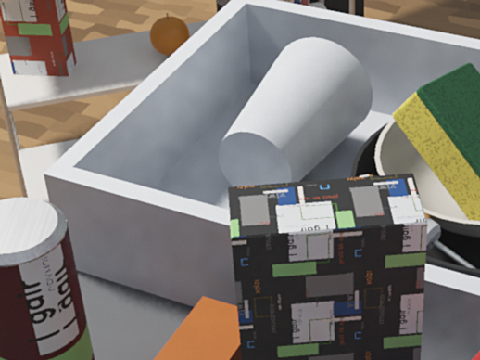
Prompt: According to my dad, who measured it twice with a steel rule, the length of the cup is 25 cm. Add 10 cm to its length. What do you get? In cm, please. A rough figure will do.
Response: 35 cm

